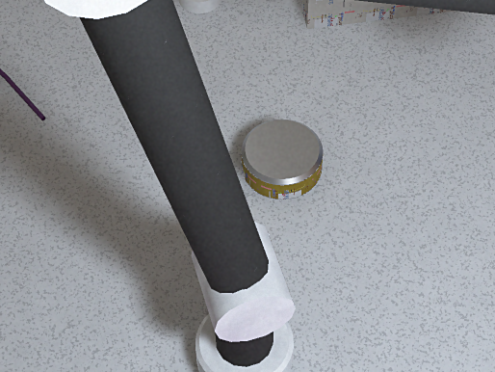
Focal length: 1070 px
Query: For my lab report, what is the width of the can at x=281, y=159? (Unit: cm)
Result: I'd put it at 8.2 centimetres.
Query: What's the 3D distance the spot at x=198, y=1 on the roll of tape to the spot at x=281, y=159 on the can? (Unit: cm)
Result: Just about 26 centimetres.
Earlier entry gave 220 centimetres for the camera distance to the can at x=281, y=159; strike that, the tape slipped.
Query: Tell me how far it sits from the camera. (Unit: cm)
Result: The can at x=281, y=159 sits about 109.5 centimetres away.
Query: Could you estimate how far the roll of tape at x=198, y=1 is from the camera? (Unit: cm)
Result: It's 125 centimetres away.
